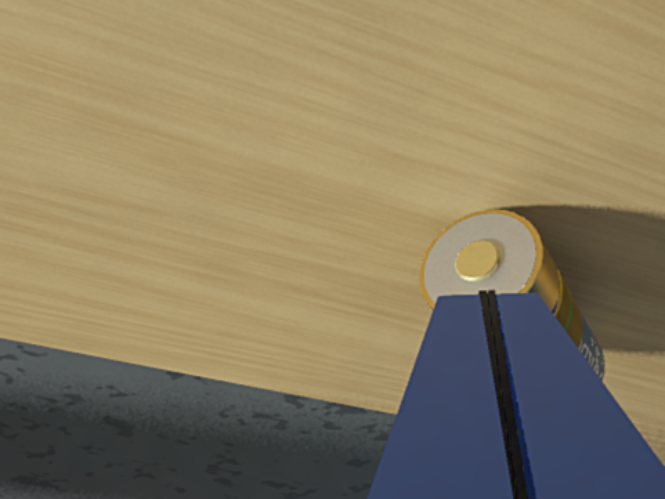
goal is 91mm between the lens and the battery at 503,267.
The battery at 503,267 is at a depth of 156mm.
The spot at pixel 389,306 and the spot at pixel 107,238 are 66mm apart.
